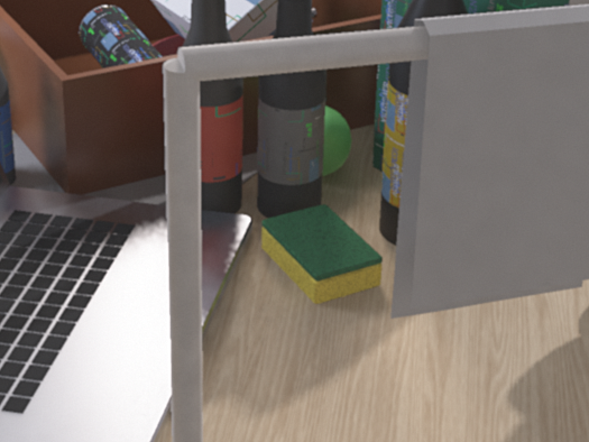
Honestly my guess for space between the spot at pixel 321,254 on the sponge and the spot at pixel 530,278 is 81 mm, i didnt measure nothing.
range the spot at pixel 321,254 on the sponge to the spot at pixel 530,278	430 mm
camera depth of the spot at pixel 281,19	1153 mm
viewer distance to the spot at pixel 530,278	720 mm
